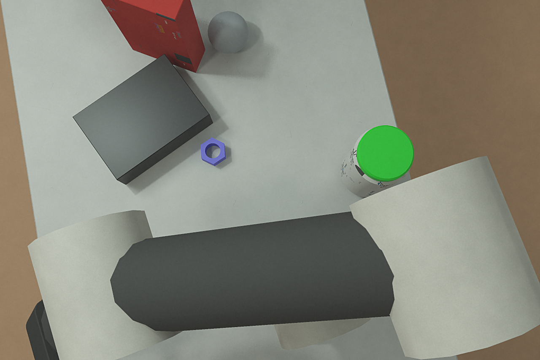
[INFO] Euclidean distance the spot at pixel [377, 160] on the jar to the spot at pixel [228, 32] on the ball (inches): 11
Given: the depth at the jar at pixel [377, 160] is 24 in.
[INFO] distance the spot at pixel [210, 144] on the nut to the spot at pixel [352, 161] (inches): 8
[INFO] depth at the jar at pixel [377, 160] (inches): 24
